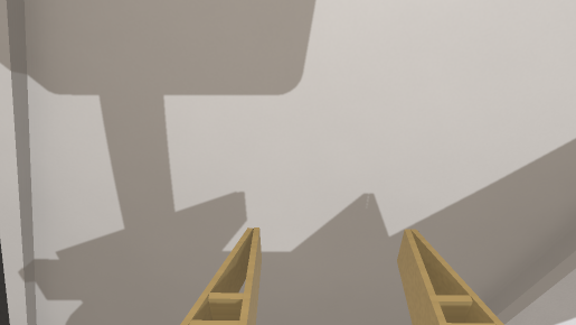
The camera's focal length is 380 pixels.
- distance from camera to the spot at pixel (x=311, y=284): 6.2 inches
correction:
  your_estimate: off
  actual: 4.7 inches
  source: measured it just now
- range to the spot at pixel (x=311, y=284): 4.7 inches
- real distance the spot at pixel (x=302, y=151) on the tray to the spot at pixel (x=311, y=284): 2 inches
